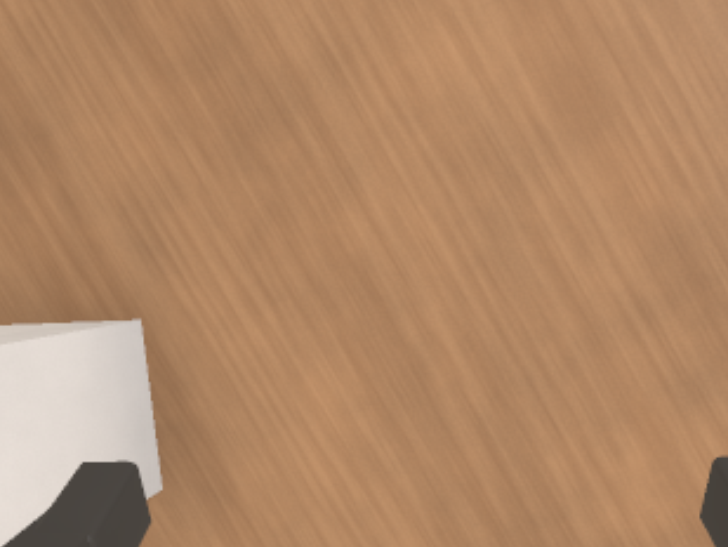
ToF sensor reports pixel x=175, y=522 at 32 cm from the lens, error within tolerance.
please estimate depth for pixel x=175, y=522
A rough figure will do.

That's 32 cm.

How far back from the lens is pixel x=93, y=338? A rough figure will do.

29 cm from the camera.

